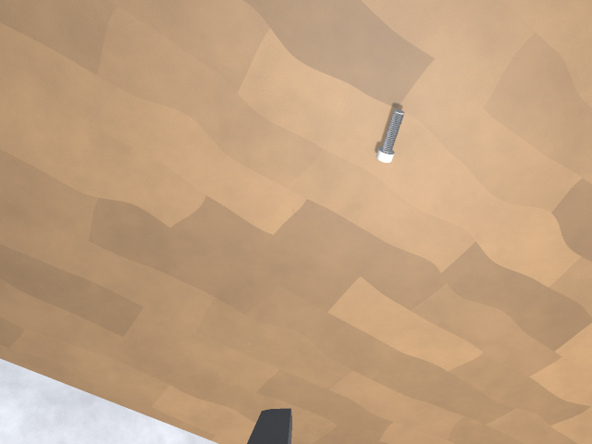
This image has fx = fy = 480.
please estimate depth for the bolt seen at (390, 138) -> The camera is 346 mm from the bolt seen at (390, 138).
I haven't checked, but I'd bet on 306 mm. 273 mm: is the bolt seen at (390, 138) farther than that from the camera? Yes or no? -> yes
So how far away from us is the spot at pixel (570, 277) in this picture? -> Somewhere near 412 mm.
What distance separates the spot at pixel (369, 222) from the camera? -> About 398 mm from the camera.
